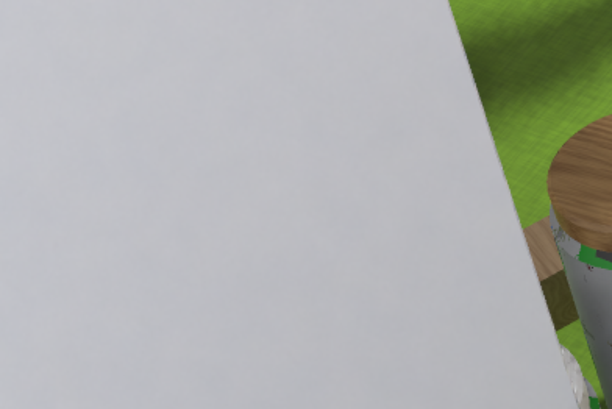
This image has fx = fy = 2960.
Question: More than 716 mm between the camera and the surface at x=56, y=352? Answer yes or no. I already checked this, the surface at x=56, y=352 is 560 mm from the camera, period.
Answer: no

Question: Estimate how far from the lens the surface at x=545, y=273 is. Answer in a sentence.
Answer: The depth is 932 mm.

